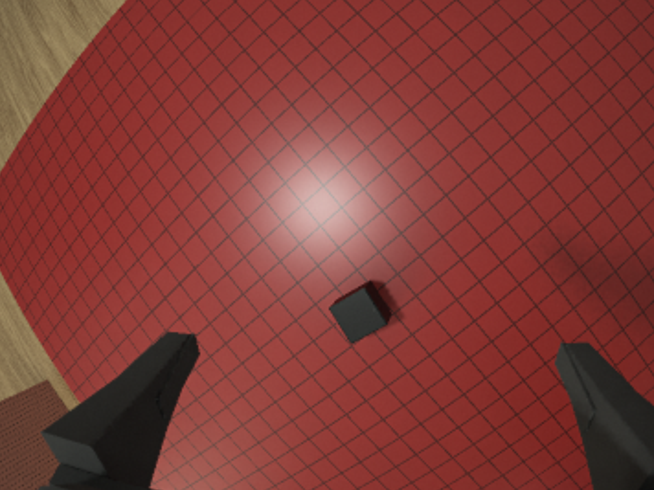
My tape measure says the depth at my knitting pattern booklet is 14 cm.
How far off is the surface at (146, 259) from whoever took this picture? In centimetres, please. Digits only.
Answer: 50.5
